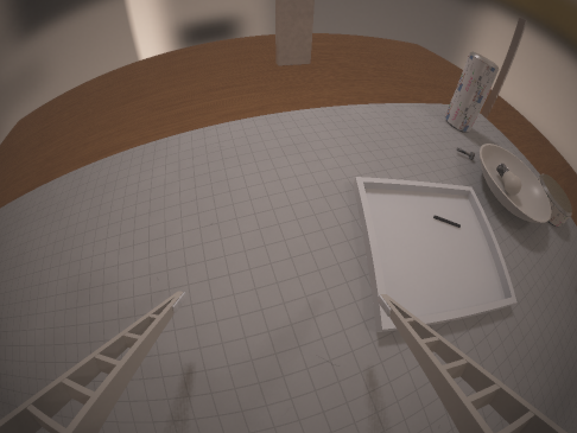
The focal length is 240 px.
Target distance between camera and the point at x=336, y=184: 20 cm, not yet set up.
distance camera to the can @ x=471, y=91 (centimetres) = 26.3
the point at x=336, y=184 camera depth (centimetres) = 23.4
